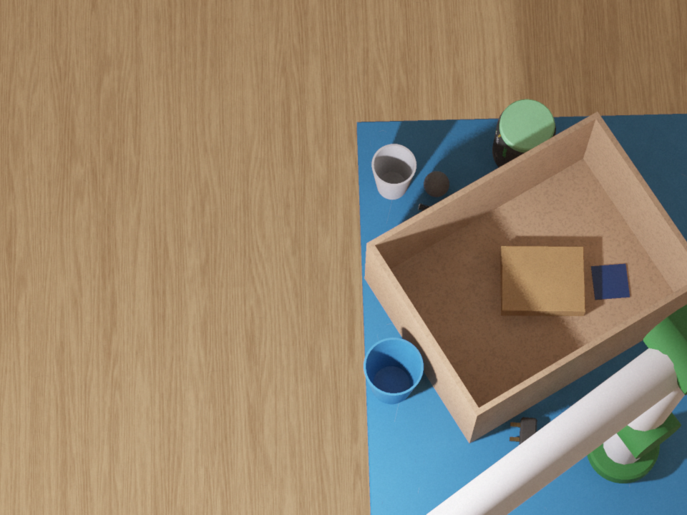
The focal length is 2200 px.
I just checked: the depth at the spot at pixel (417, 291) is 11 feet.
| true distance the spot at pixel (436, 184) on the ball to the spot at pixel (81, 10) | 4 feet |
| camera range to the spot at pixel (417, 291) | 11 feet |
